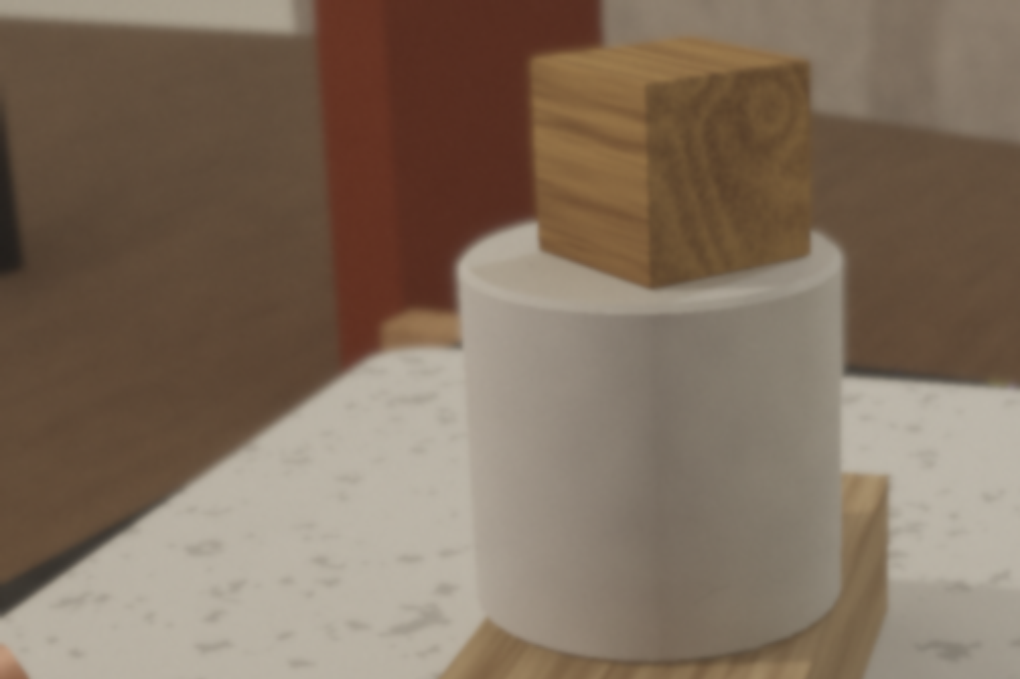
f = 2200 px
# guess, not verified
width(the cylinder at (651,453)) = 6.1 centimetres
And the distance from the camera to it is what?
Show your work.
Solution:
Real size ≈ 6.1 cm
Endpoints: (470, 442), (841, 445)
Size in the image = √((841 - 470)² + (445 - 442)²) = 371 px
Distance from the camera = focal length × real size / size in the image = 2200 × 6.1 / 371 = 36.2 cm
